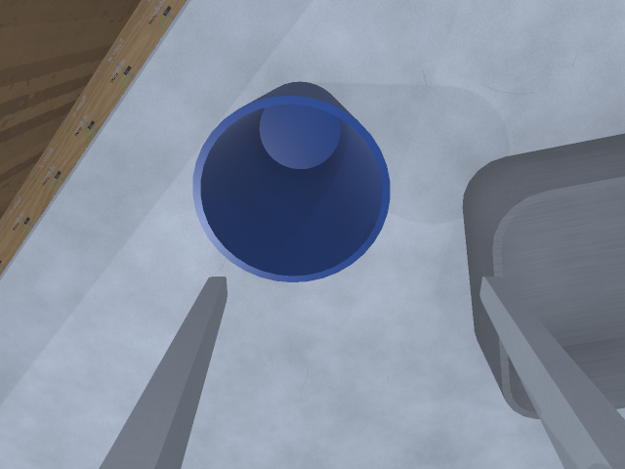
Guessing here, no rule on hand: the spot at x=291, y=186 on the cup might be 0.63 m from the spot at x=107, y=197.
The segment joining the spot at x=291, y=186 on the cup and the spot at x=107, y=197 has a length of 0.12 m.
